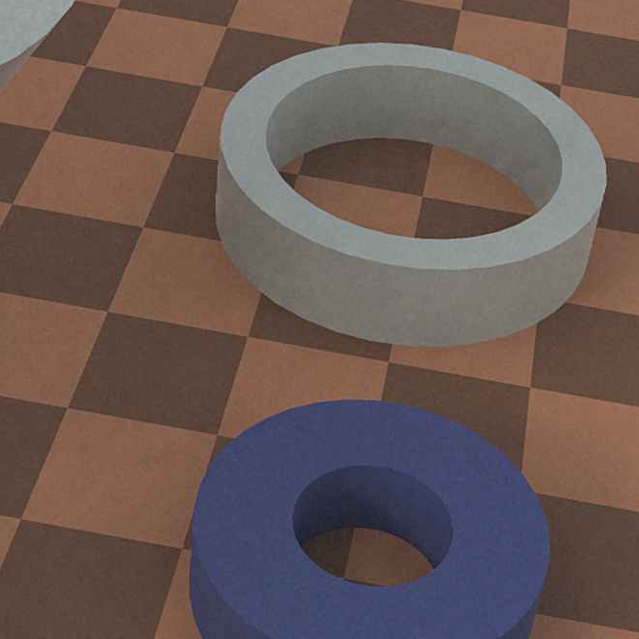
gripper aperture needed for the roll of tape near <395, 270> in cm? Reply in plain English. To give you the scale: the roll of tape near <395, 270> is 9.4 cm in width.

9.4 cm

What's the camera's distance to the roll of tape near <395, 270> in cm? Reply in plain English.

It's 39.1 cm away.

